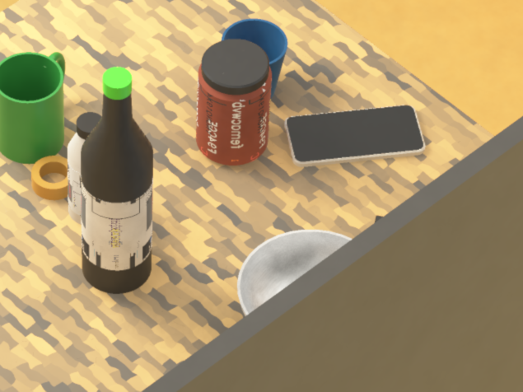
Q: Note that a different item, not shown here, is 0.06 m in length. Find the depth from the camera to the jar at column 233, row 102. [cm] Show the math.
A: Physical span ≈ 14.6 cm
Edges: (231, 165), (236, 39)
Span in pixels = √((236 - 231)² + (165 - 39)²) = 126 px
Focal length ≈ 2990 px
Distance from the camera = focal length × physical span / span in pixels = 2990 × 14.6 / 126 = 346.5 cm
